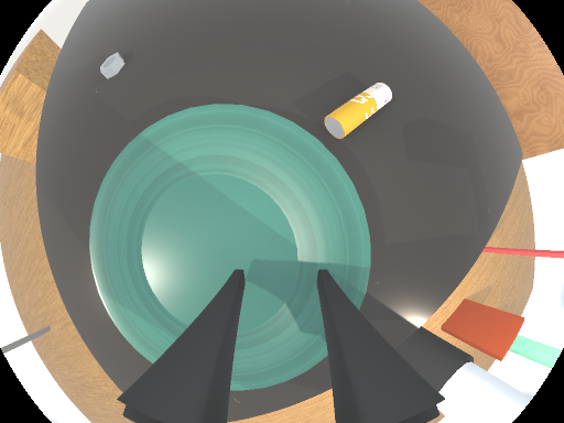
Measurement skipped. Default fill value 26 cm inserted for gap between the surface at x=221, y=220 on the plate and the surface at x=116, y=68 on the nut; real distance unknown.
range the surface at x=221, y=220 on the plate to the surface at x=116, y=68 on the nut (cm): 20.6
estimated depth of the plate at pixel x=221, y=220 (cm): 11.3
